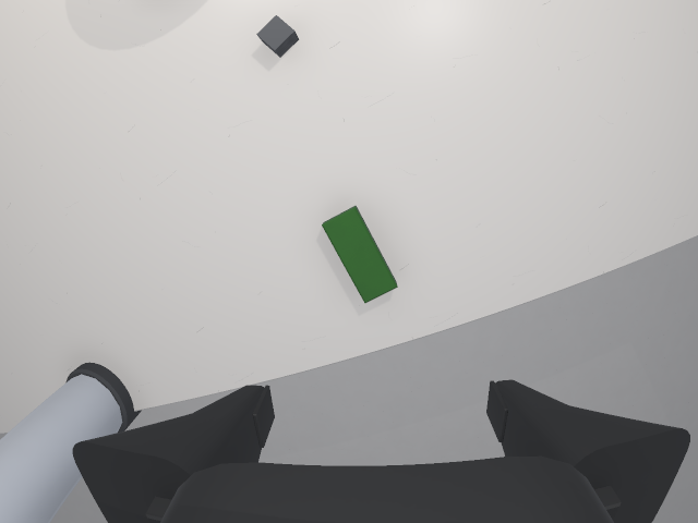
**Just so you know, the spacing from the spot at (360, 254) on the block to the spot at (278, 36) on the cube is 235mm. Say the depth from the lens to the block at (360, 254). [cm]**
About 39.4 cm.

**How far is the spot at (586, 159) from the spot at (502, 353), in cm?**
About 123.7 cm.

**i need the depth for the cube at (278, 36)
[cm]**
About 34.9 cm.

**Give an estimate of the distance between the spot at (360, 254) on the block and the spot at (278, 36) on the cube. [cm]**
23.5 cm.

